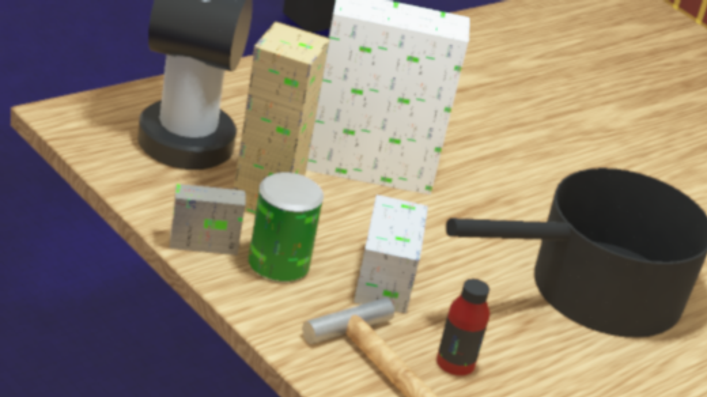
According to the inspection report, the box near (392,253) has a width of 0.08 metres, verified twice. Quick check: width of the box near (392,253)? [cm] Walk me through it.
Real size = 8.0 cm (as stated)
Answer: 8.0 cm
